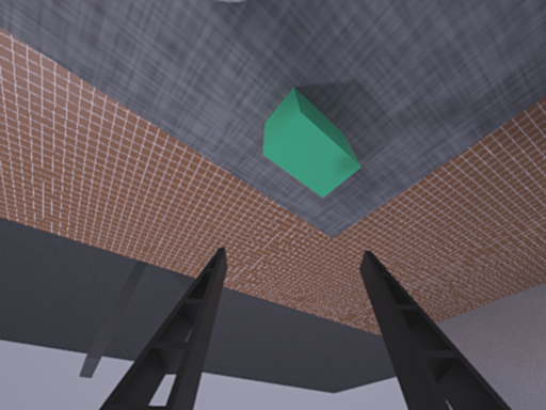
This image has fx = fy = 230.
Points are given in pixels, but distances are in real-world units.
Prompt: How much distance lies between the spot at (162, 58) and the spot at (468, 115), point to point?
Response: 31.8 cm

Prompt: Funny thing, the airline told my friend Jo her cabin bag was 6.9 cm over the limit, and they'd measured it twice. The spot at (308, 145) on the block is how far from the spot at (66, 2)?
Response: 23 cm

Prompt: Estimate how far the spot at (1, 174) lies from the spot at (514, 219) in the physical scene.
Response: 73.1 cm

